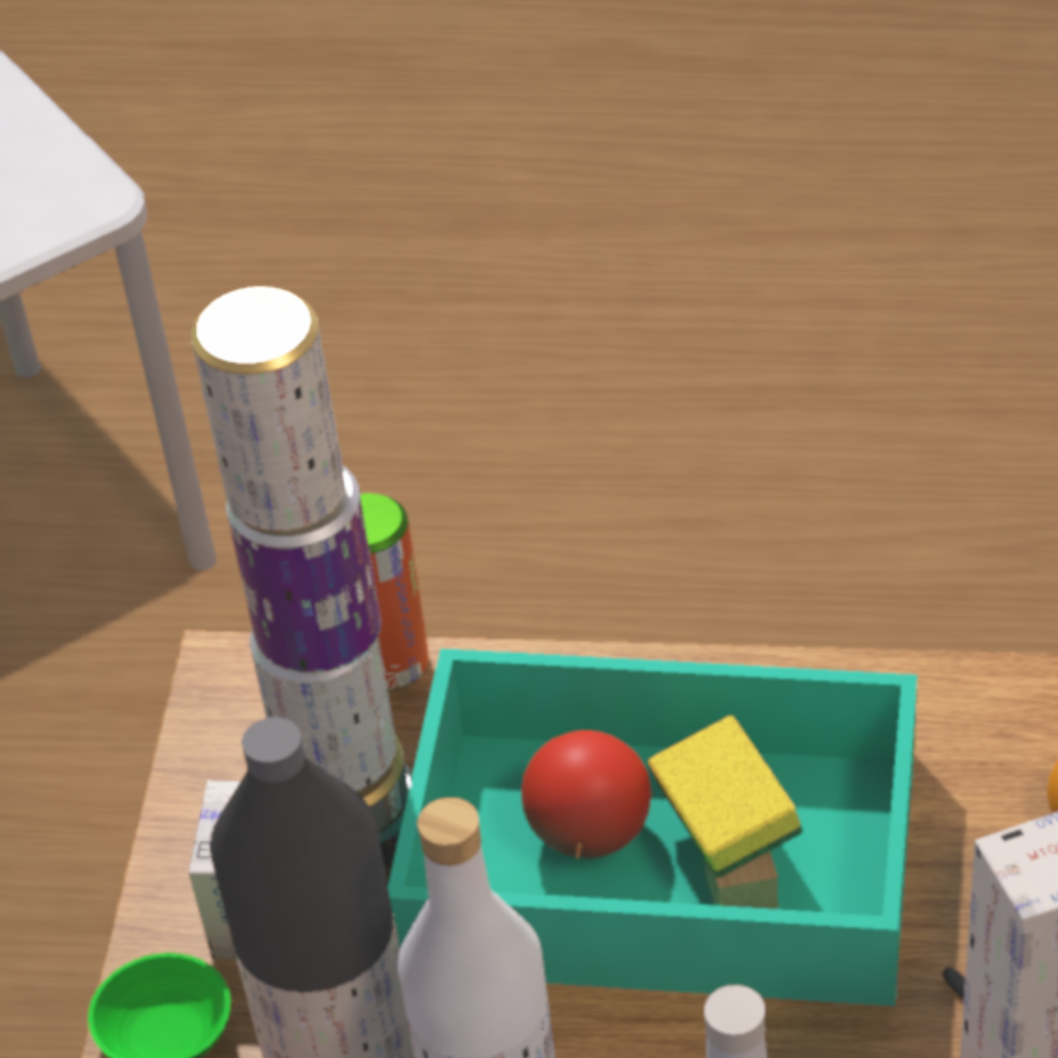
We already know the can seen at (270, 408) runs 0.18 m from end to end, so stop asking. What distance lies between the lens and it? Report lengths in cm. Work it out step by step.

Physical span ≈ 18.0 cm (your figure)
Edge pixels: (246, 289), (294, 529)
Span in pixels = √((294 - 246)² + (529 - 289)²) = 245 px
Focal length ≈ 2890 px
Depth = focal length × physical span / span in pixels = 2890 × 18.0 / 245 = 212.3 cm
